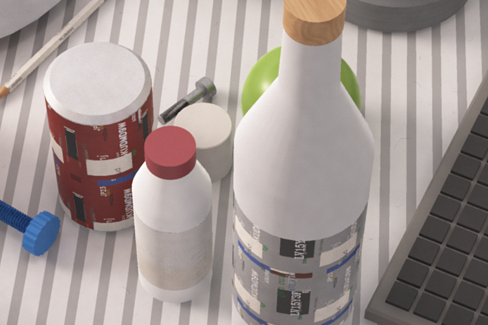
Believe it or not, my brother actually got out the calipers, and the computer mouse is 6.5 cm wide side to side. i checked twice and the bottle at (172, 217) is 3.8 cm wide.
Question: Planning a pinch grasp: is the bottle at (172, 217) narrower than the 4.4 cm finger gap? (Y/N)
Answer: Y

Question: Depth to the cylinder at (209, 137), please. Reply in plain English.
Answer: 81 cm from the camera.

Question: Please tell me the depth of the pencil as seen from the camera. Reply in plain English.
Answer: The camera is 88.3 cm from the pencil.

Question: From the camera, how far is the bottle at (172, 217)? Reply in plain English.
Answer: 72.5 cm.

